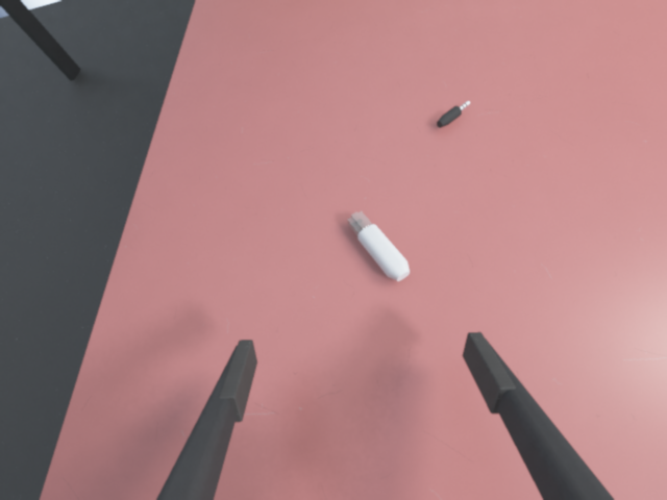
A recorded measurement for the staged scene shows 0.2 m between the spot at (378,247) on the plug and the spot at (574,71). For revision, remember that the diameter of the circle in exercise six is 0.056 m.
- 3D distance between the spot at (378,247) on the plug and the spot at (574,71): 0.2 m
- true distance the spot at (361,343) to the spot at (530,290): 0.084 m
